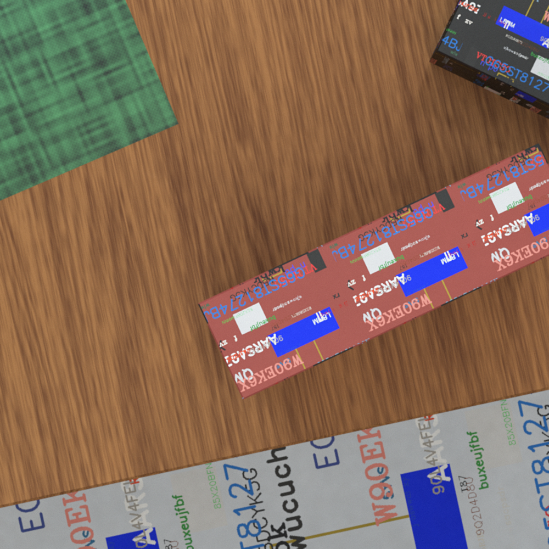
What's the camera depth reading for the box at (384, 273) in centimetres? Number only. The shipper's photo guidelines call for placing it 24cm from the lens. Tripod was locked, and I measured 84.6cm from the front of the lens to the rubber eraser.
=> 114.2
